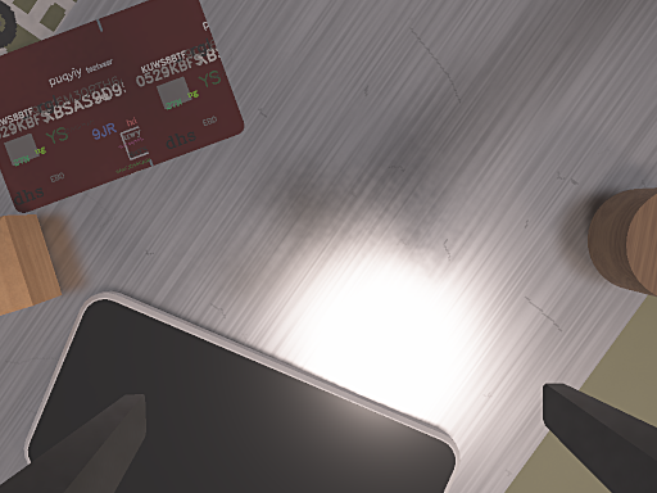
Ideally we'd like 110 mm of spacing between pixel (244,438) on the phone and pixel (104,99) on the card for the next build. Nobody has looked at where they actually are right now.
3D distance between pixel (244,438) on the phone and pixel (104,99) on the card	127 mm
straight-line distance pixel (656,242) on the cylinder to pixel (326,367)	115 mm
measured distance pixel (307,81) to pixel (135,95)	60 mm
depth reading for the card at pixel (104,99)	244 mm
